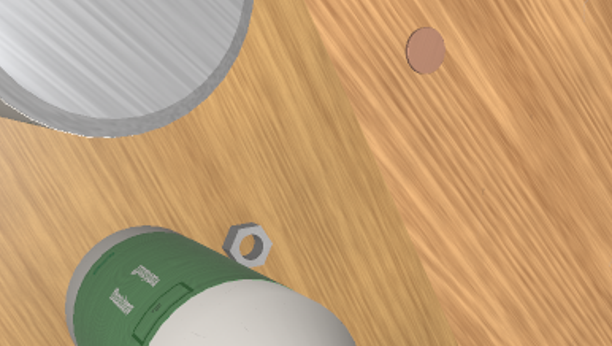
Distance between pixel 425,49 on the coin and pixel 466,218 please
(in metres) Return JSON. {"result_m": 0.081}
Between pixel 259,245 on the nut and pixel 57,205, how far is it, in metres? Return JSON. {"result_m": 0.081}
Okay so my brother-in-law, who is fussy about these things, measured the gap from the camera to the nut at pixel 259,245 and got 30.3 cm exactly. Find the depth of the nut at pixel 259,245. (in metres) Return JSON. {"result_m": 0.303}
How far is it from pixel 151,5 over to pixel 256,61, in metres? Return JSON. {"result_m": 0.146}
